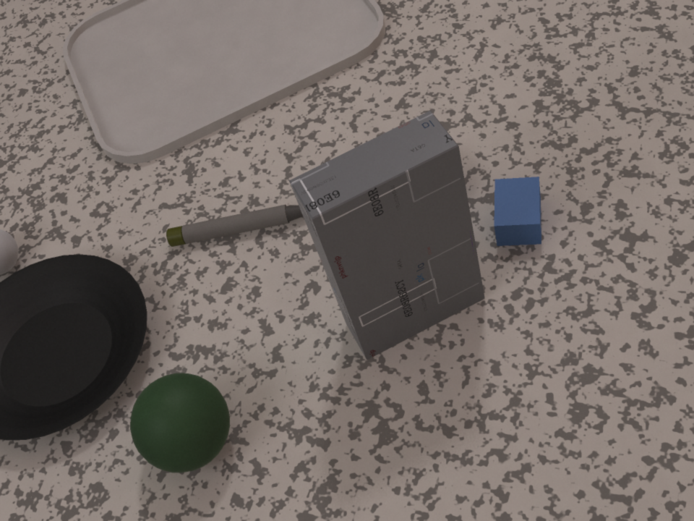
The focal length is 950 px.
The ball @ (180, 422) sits 24 inches from the camera.
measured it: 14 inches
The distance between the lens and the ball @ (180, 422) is 14 inches.
